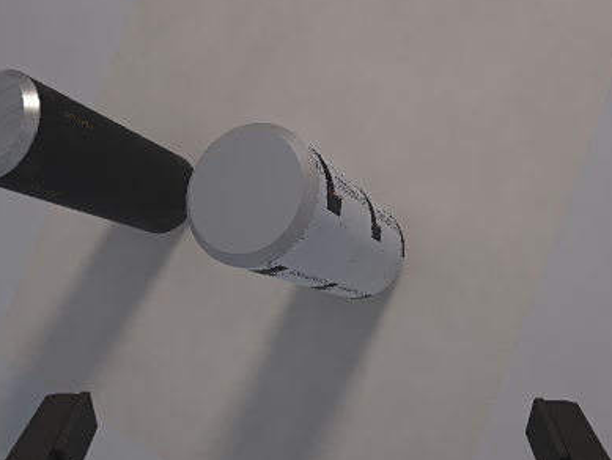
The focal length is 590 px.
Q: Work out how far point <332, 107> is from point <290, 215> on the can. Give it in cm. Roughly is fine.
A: 17 centimeters
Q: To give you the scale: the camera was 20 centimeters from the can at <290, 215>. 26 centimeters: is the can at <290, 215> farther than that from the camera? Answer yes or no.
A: No
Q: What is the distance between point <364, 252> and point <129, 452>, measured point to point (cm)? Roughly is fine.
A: 21 centimeters
